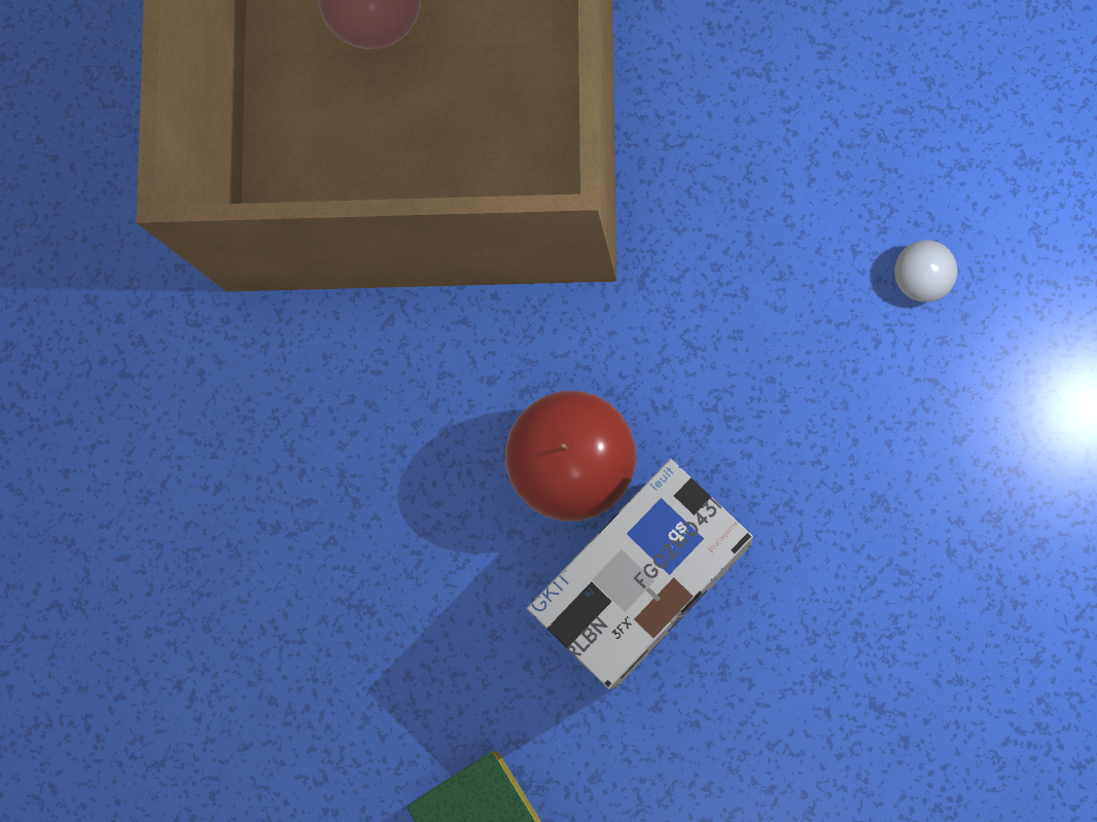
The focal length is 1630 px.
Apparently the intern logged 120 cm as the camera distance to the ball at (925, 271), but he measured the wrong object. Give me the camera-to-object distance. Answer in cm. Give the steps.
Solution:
Physical size: about 3.9 cm
Edges: (895, 265), (956, 276)
Size in the image = sqrt((956 - 895)^2 + (276 - 265)^2) = 62 px
Distance from the camera = focal length * physical size / size in the image = 1630 * 3.9 / 62 = 102.5 cm
